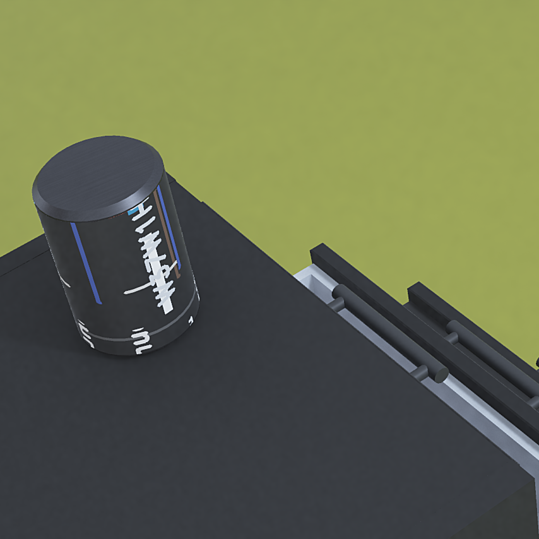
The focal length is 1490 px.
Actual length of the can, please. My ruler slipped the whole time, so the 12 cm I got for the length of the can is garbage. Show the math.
Distance ≈ 84.3 cm
Edge pixels: (84, 140), (154, 350)
Apparent span = √((154 − 84)² + (350 − 140)²) = 221 px
Physical span = distance × apparent span ÷ focal length = 84.3 × 221 ÷ 1490 = 12.5 cm
